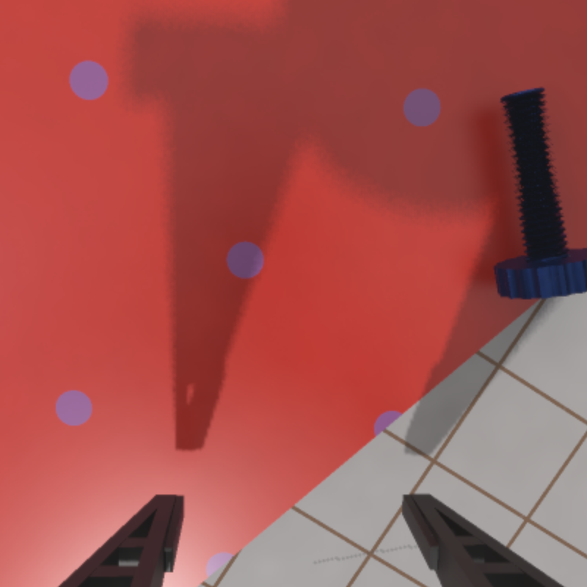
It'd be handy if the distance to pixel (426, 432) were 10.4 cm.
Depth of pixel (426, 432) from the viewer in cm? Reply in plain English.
The distance between the lens and pixel (426, 432) is 13.2 cm.

